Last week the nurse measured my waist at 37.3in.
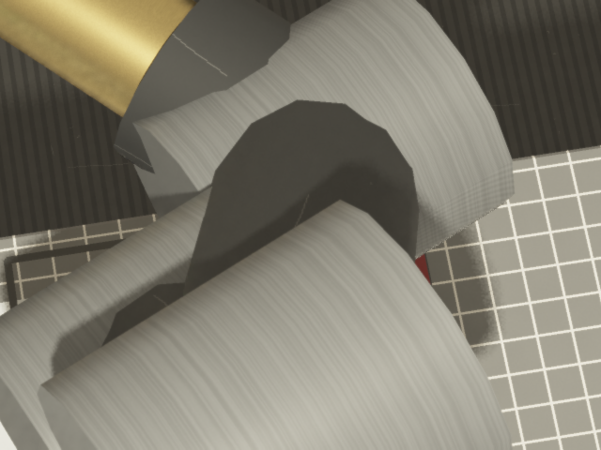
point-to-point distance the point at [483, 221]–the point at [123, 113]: 8.4in
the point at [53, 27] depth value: 42.3in
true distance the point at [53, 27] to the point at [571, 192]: 10.9in
